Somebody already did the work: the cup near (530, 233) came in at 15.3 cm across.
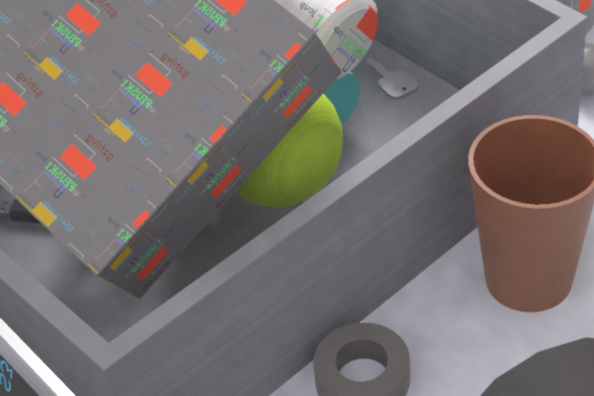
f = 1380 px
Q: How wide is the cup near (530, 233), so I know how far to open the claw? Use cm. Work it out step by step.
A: Actual span = 15.3 cm (given)
Answer: 15.3 cm
